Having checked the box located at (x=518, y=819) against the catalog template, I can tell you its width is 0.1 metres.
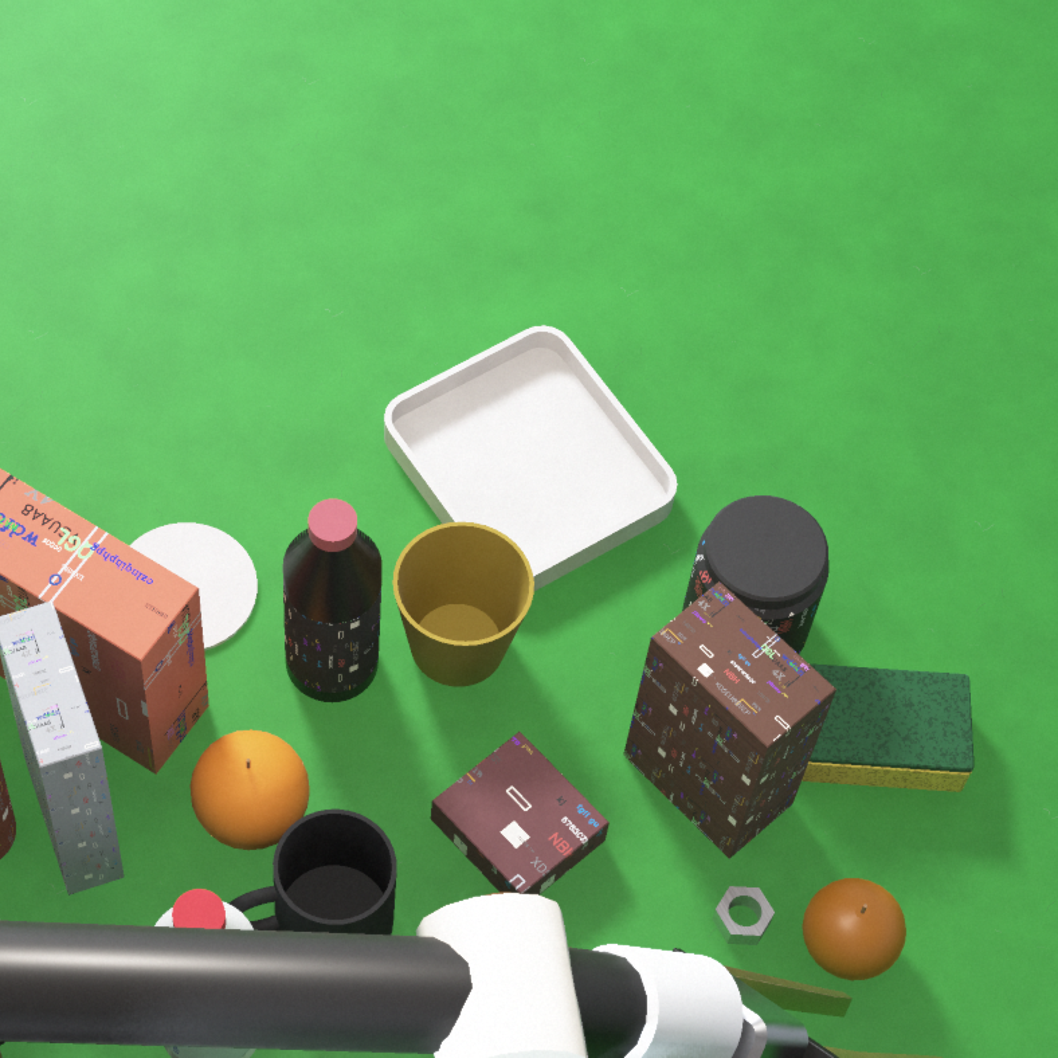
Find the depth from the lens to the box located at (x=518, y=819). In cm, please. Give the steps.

True size = 10.0 cm, as given
Opposite edges: (471, 769), (567, 871)
Apparent size = sqrt((567 - 471)^2 + (871 - 769)^2) = 140 px
Focal length ≈ 2640 px
Distance = focal length * true size / apparent size = 2640 * 10.0 / 140 = 188.6 cm
